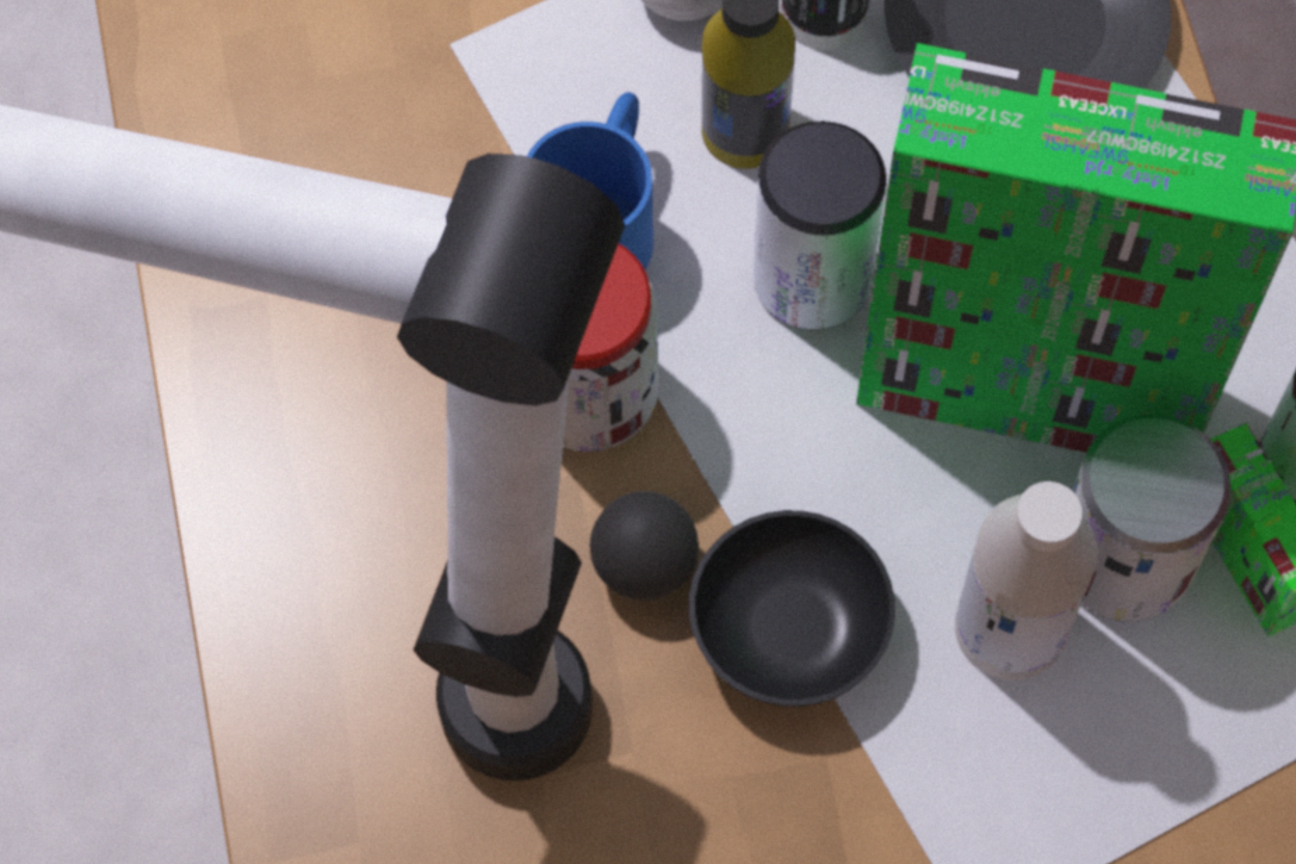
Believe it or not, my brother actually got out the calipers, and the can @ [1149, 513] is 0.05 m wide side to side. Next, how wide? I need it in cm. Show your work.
True span ≈ 5.0 cm (given)
Answer: 5.0 cm
